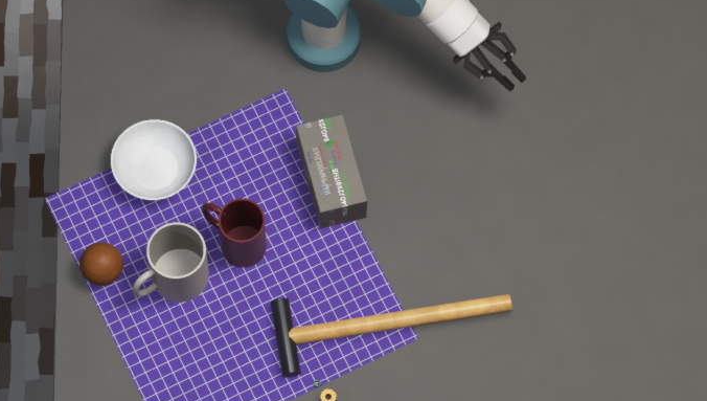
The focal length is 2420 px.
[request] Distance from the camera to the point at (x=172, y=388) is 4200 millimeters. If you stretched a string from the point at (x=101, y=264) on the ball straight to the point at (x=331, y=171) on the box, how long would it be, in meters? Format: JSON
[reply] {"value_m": 0.43}
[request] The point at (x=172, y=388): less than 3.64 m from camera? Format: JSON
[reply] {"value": false}
